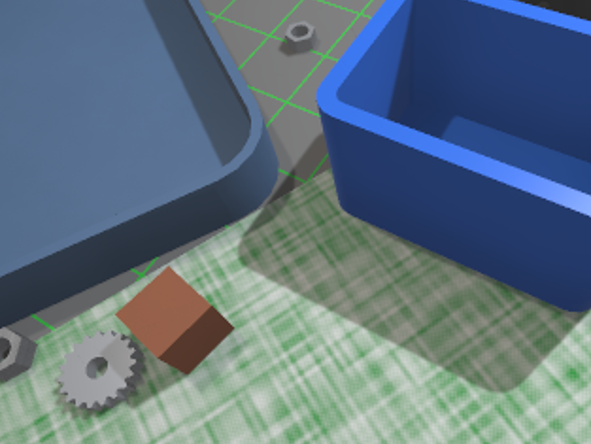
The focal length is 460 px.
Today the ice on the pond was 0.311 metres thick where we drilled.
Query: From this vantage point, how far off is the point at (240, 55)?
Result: Around 0.31 metres.
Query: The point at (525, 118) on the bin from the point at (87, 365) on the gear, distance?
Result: Around 0.233 metres.
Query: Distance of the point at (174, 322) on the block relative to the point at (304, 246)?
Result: Around 0.071 metres.
